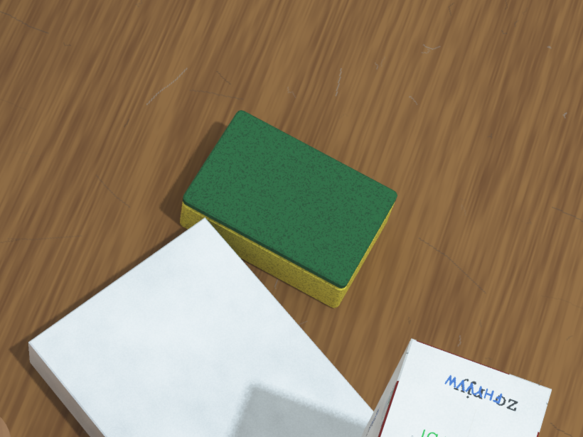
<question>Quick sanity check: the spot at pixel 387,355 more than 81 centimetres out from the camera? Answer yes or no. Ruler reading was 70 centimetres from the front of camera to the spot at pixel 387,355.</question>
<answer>no</answer>
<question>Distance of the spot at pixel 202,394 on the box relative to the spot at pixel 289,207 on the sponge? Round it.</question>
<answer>It comes to 9 centimetres.</answer>
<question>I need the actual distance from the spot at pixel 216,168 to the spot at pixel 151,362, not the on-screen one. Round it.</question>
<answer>9 centimetres</answer>
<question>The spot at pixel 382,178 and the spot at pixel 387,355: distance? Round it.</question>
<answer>I get 8 centimetres.</answer>
